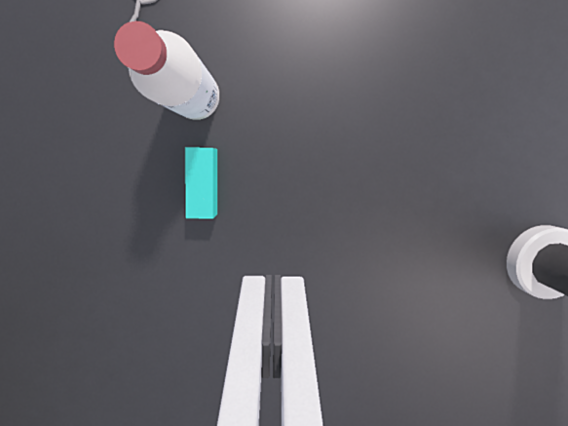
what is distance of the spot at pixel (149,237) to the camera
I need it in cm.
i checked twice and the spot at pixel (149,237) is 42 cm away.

42 cm.

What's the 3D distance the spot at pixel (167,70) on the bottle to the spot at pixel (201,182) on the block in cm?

15.1 cm.

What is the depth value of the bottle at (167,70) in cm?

24.7 cm.

